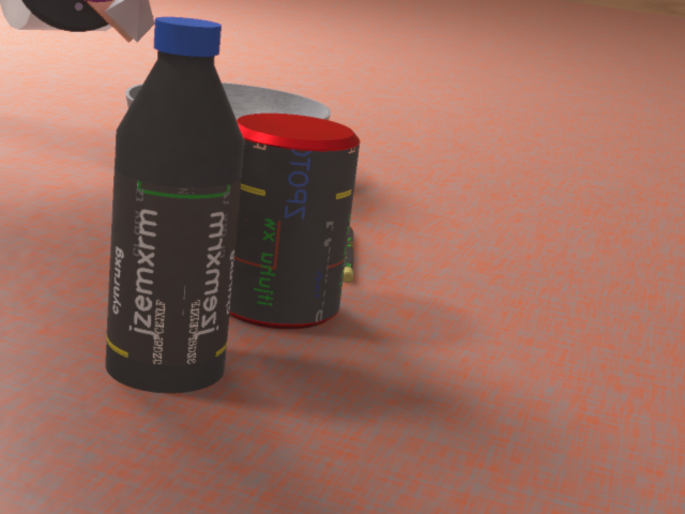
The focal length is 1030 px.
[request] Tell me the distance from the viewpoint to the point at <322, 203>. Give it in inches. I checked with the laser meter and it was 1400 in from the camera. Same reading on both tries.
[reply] That 1400 in doesn't fit this picture. I'd estimate 22.1 in.
